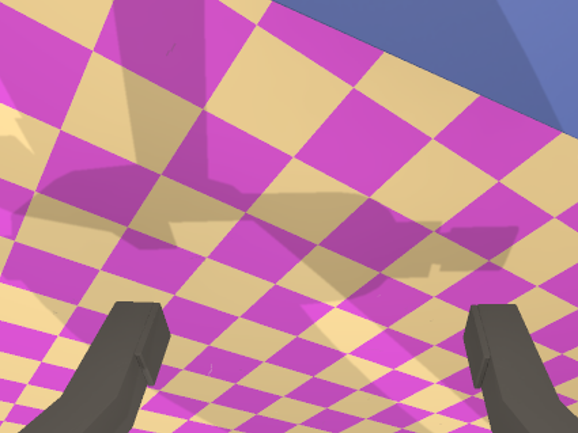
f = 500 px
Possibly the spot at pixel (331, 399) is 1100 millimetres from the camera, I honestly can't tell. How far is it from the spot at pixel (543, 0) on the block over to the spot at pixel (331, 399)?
179 millimetres

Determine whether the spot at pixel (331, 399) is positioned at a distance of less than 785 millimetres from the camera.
yes

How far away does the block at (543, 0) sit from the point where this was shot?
60 millimetres

